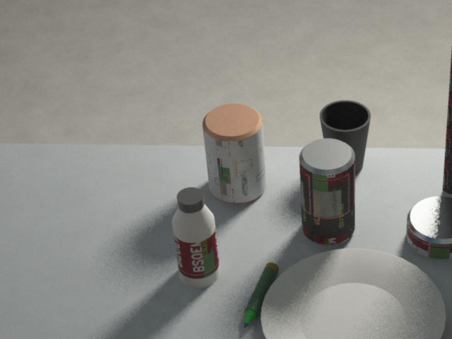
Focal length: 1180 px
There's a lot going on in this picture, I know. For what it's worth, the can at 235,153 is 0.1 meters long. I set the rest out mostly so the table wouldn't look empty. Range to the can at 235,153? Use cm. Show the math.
Actual size ≈ 10.0 cm (given)
Opposite edges: (230, 103), (239, 203)
Size in the image = sqrt((239 - 230)^2 + (203 - 103)^2) = 100 px
Depth = focal length * actual size / size in the image = 1180 * 10.0 / 100 = 118.0 cm
